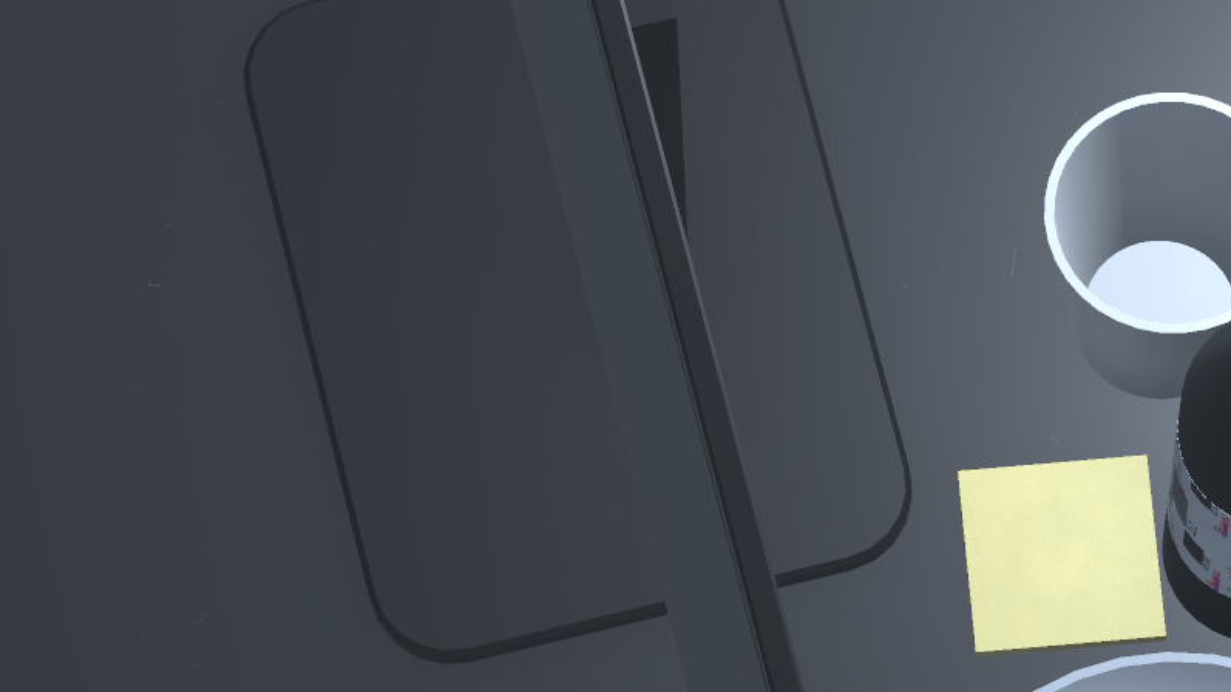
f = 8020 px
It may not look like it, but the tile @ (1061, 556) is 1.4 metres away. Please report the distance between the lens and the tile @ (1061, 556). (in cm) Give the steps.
Distance from the camera = 140.0 cm (as stated)
So the depth is 140.0 cm.
